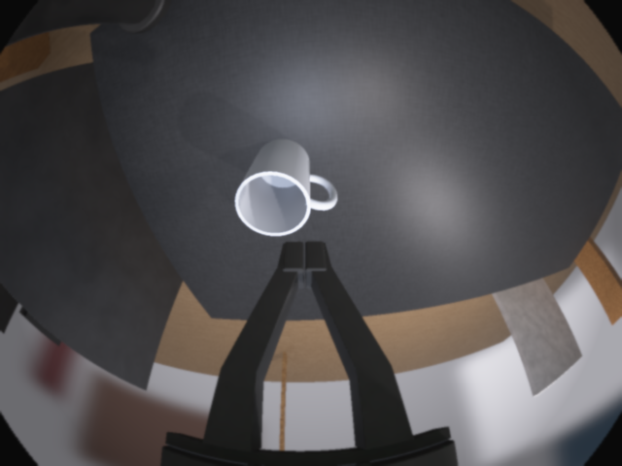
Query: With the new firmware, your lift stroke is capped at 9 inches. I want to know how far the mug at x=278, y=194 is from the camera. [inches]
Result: It's 13 inches away.
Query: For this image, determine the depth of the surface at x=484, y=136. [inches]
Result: 11 inches from the camera.
